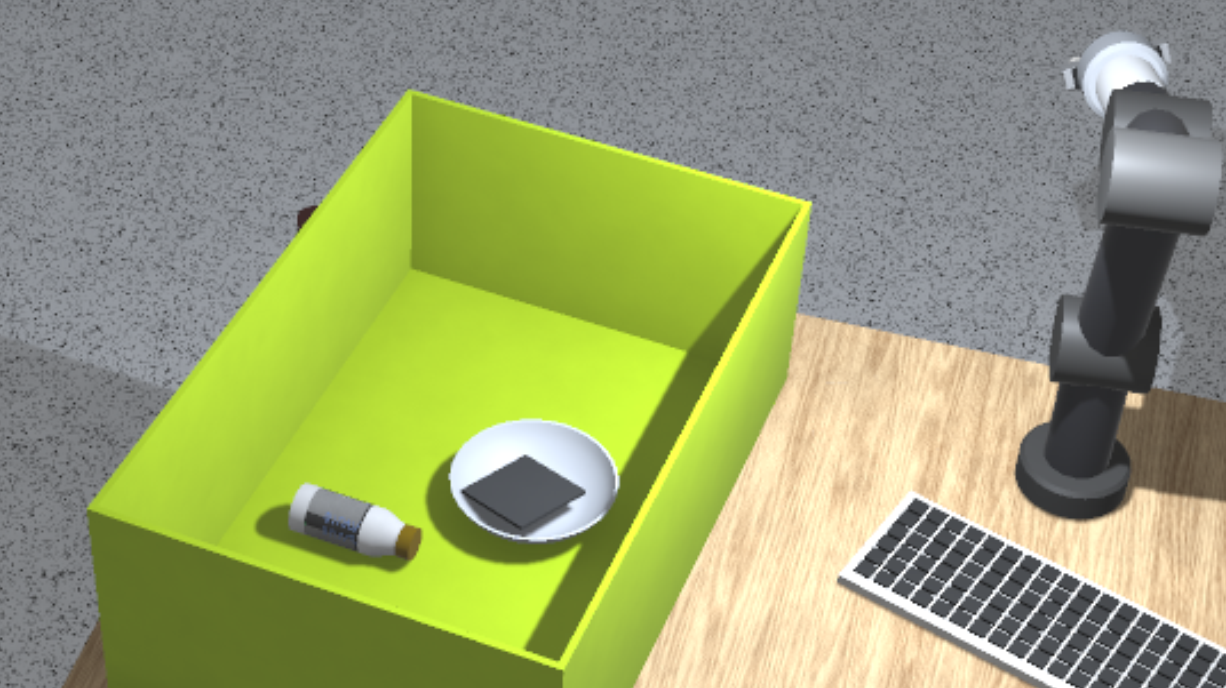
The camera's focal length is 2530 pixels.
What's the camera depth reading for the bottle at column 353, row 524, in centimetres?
221 centimetres.
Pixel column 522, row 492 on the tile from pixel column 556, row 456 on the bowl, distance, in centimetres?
The distance is about 7 centimetres.
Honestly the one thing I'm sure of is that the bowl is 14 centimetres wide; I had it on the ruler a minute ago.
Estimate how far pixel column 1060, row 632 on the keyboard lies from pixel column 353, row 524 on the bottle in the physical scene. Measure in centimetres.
It comes to 58 centimetres.
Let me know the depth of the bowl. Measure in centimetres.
It's 218 centimetres away.
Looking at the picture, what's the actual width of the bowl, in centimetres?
14 centimetres, as you mentioned.
